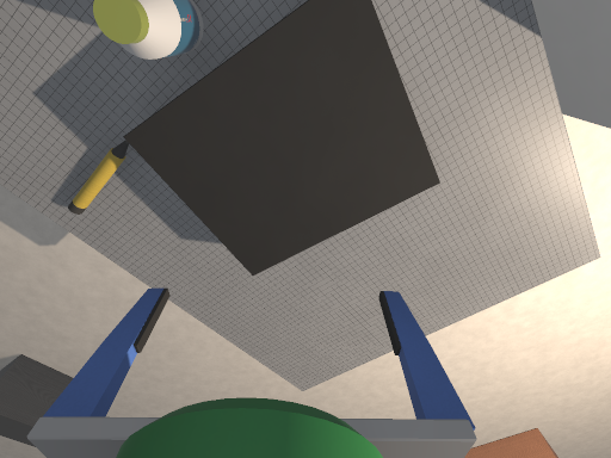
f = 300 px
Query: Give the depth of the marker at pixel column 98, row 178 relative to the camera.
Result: about 369 mm
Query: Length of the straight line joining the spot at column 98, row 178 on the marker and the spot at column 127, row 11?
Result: about 232 mm
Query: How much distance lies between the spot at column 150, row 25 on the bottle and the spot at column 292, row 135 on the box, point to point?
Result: about 141 mm
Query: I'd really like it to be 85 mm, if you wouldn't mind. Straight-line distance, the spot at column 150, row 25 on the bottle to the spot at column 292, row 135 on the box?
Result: about 141 mm
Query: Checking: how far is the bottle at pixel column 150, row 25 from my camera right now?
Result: about 218 mm
